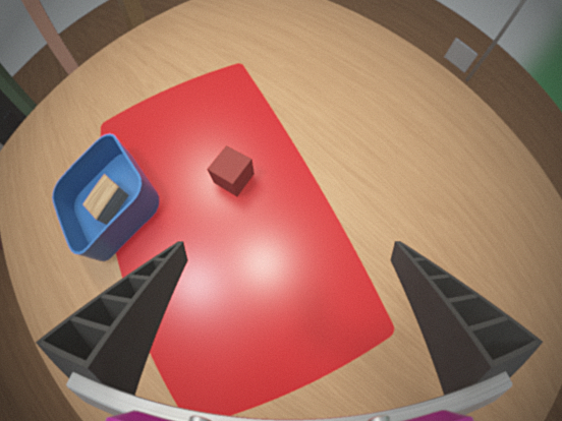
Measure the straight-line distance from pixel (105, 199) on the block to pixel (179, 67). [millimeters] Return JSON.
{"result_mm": 305}
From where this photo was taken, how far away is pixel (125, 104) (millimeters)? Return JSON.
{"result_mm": 377}
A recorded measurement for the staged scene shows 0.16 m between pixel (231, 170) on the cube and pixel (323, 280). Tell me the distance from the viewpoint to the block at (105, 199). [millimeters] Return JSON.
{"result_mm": 257}
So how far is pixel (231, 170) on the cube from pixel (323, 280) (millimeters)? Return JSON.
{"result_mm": 160}
